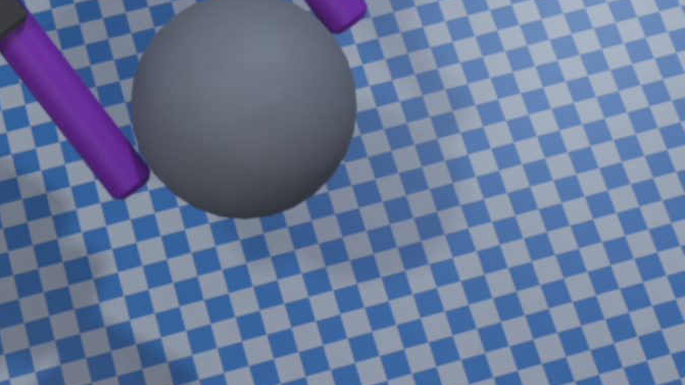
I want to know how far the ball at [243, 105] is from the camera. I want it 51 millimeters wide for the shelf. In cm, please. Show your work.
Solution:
Actual span ≈ 5.5 cm
Edge pixels: (164, 25), (323, 184)
Span in pixels = √((323 - 164)² + (184 - 25)²) = 225 px
Focal length ≈ 1380 px
Distance from the camera = focal length × actual span / span in pixels = 1380 × 5.5 / 225 = 33.7 cm
